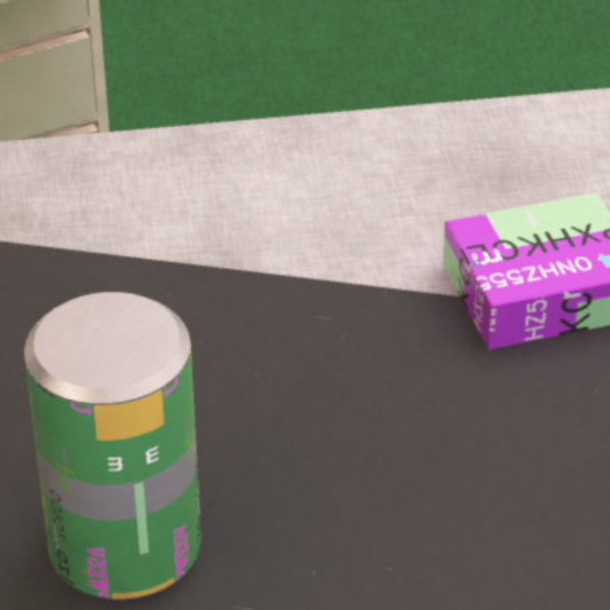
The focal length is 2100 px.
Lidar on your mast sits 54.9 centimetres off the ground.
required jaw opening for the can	6.4 centimetres
